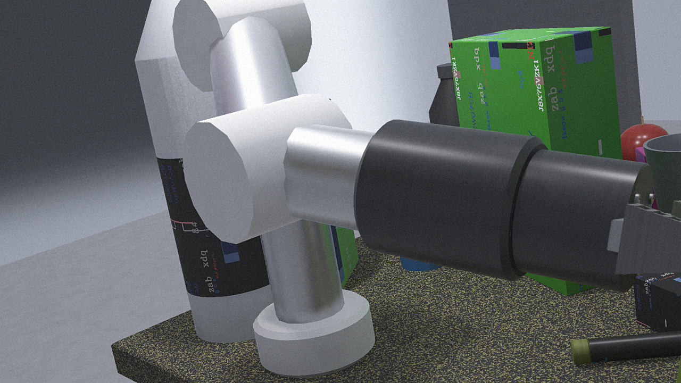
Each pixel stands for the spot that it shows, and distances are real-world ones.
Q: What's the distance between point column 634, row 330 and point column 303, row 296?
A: Approx. 230 millimeters
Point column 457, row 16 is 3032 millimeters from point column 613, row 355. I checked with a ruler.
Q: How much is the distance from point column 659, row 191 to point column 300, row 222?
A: Approx. 348 millimeters
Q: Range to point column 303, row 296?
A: Approx. 578 millimeters
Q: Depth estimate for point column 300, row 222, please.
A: Approx. 566 millimeters
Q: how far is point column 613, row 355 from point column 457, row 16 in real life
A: 3032 millimeters
